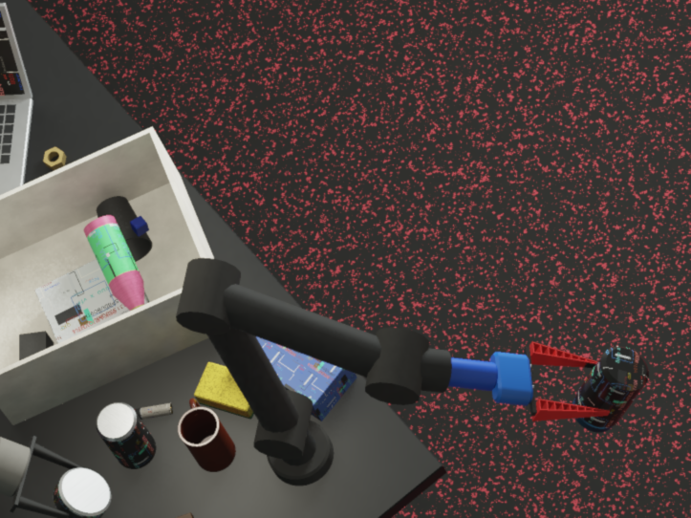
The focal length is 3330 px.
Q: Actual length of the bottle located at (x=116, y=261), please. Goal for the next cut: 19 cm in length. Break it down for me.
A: Distance ≈ 528.7 cm
Opposite edges: (96, 219), (137, 307)
Size in the image = √((137 - 96)² + (307 - 219)²) = 97 px
Actual size = distance · size in the image / focal length = 528.7 · 97 / 3330 = 15.4 cm
